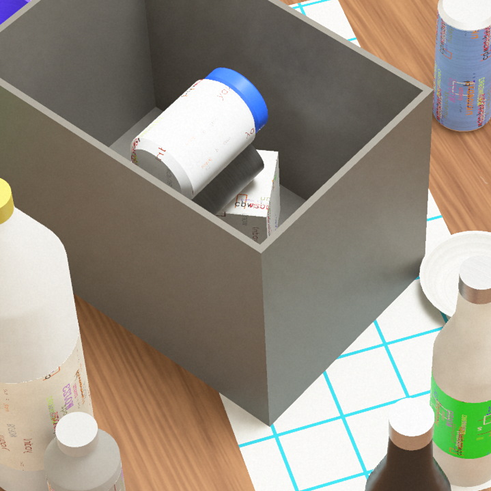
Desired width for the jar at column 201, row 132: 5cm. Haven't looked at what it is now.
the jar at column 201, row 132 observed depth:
155cm
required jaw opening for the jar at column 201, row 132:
6cm
